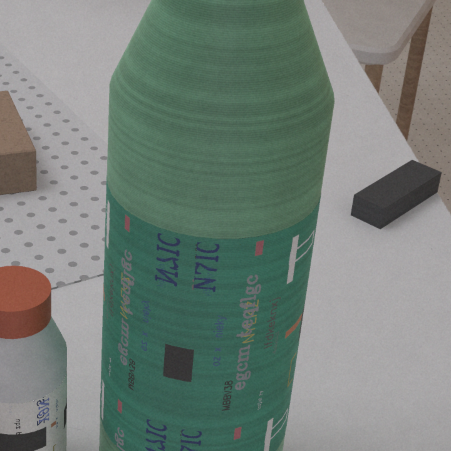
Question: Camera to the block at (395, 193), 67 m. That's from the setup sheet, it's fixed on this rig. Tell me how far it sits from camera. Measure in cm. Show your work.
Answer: 67 m can't be right, so I'll go by the picture.
Physical size: about 2.5 cm
Edges: (385, 175), (407, 211)
Size in the image = sqrt((407 - 385)^2 + (211 - 175)^2) = 42 px
Focal length: about 1130 px
Distance = focal length * physical size / size in the image = 1130 * 2.5 / 42 = 67.3 cm
